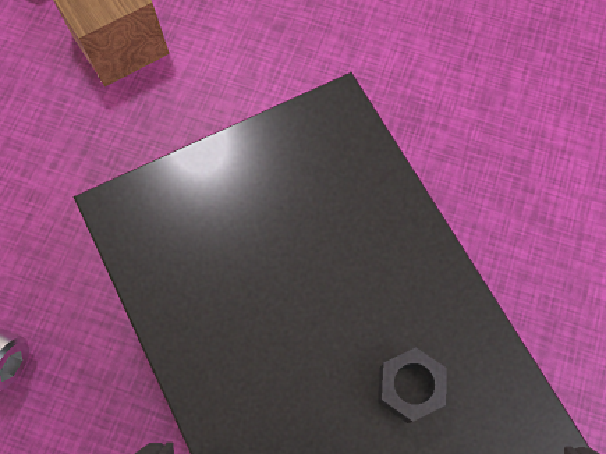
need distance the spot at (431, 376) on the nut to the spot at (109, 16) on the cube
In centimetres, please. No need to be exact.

Approximately 22 centimeters

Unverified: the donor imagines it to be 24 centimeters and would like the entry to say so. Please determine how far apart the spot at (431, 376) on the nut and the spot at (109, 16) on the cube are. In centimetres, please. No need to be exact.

Approximately 22 centimeters

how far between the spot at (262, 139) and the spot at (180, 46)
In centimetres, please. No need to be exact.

Approximately 13 centimeters

